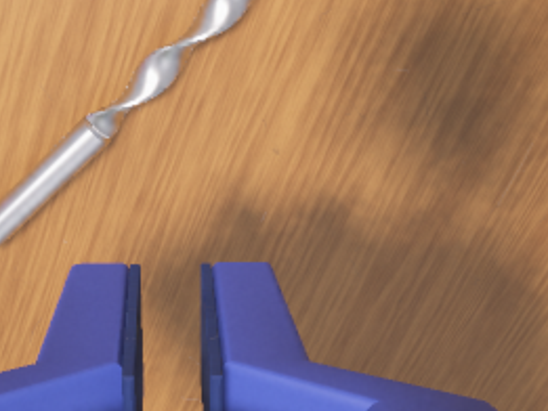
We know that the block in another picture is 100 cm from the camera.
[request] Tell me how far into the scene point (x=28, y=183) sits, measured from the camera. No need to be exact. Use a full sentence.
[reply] Point (x=28, y=183) sits 22 cm from the camera.
